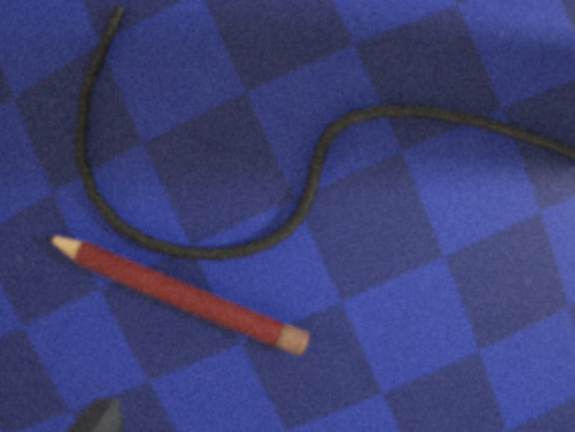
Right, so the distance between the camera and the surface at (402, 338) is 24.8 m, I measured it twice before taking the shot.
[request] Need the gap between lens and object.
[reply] Roughly 24.8 cm. The 24.8 m figure must have the wrong number or unit.
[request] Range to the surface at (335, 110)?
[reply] 23.5 cm
